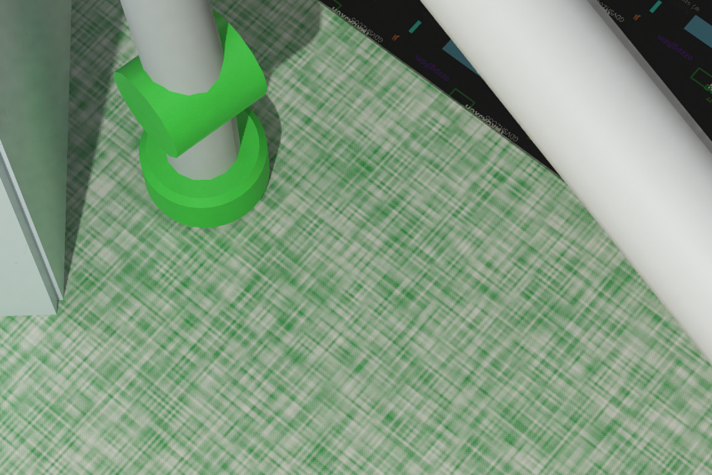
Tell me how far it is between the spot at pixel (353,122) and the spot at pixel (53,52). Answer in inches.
About 6.8 inches, straight-line.
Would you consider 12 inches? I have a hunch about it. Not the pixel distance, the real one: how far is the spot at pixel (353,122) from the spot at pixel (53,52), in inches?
That's roughly 6.8 inches.
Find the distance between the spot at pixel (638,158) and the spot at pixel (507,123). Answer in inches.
That's roughly 48.8 inches.
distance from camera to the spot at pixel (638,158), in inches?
Somewhere near 23 inches.
